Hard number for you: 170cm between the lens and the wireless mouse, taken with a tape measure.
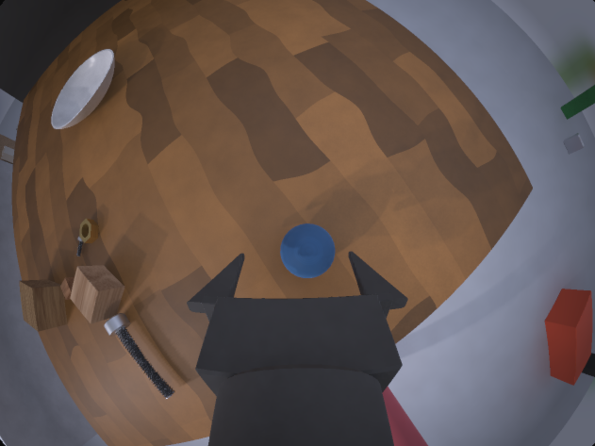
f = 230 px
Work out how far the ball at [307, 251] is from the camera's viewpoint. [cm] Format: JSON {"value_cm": 15.7}
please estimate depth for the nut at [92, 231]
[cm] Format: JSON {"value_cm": 19.5}
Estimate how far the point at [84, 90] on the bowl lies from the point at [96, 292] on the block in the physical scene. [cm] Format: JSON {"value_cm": 36.1}
